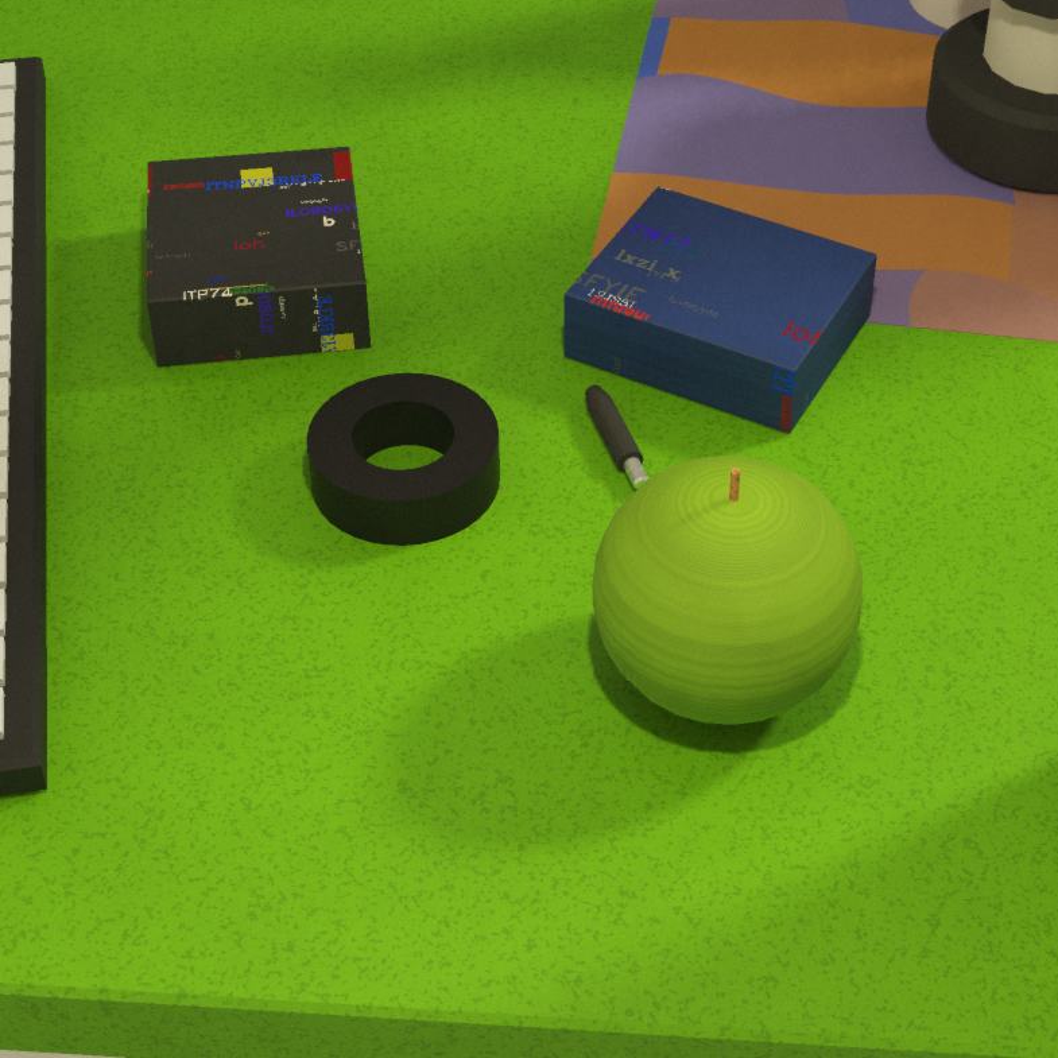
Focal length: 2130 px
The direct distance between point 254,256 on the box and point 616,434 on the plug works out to 0.139m.
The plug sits 0.683m from the camera.
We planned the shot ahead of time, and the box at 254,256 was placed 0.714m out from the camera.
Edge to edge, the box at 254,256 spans 0.071m.
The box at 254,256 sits 0.714m from the camera.
